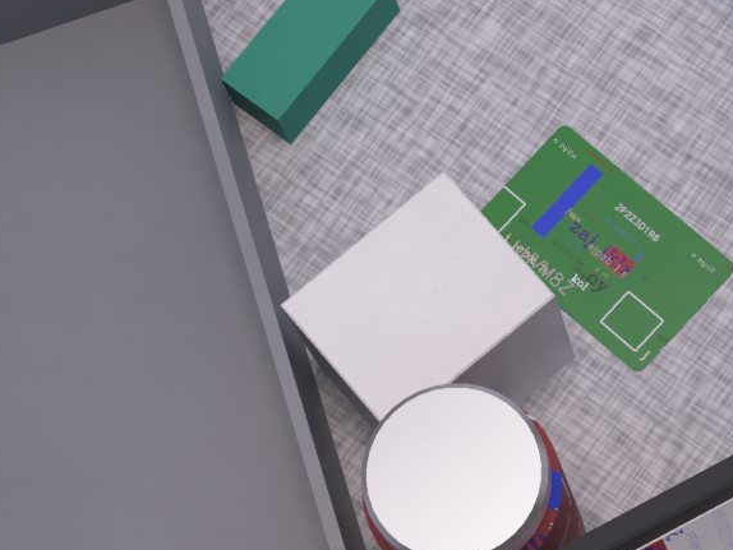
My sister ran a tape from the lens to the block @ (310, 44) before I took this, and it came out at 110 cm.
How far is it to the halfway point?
That would be 55 cm.
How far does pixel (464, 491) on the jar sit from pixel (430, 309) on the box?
I get 8.8 cm.
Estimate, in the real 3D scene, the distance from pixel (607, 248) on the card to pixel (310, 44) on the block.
I get 13.3 cm.
